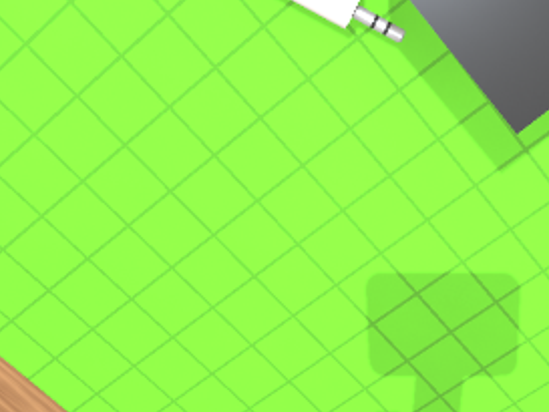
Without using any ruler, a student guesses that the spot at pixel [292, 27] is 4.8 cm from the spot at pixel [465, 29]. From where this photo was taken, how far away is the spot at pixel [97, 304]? The camera is separated from the spot at pixel [97, 304] by 26.8 cm.
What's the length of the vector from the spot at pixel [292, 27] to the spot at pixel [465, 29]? The vector from the spot at pixel [292, 27] to the spot at pixel [465, 29] has a length of 6.4 cm.
